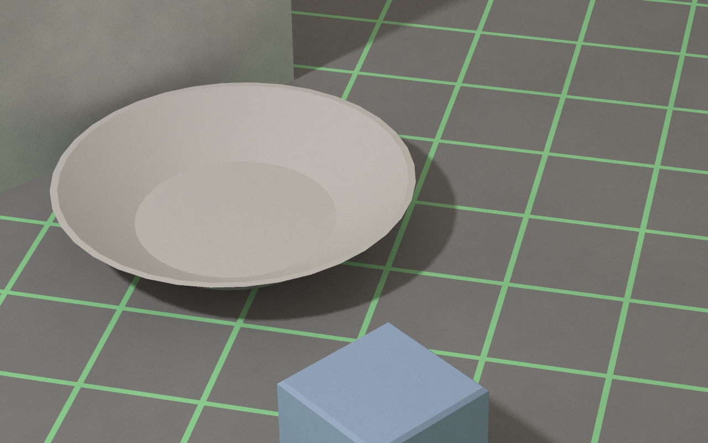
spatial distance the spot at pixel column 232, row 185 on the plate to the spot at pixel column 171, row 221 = 3.6cm.
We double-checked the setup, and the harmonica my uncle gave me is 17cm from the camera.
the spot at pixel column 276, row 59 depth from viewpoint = 96.1cm.
